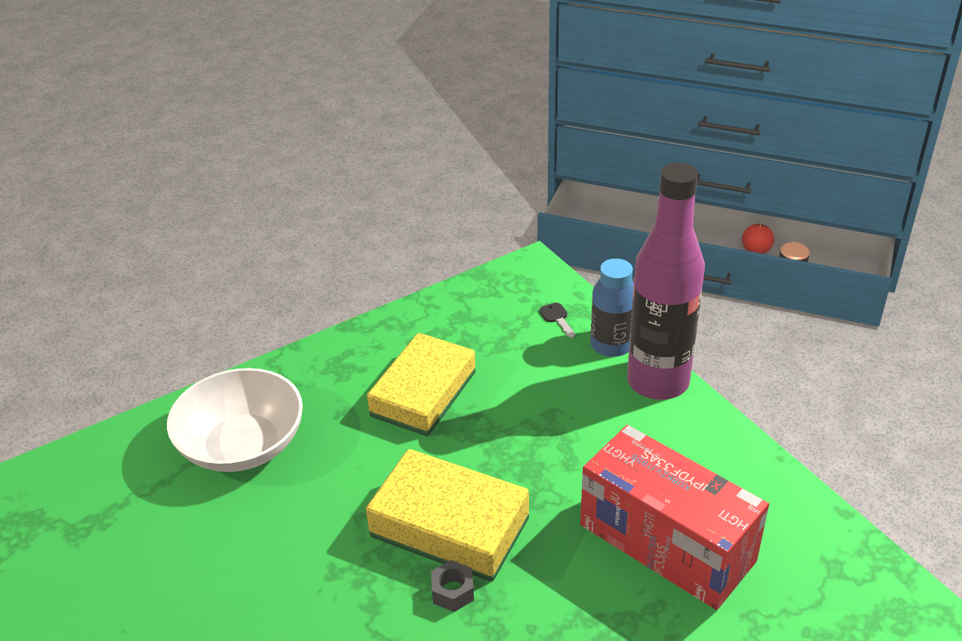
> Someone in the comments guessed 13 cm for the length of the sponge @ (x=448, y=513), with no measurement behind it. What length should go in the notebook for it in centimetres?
12
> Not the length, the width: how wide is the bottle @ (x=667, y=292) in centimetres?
6
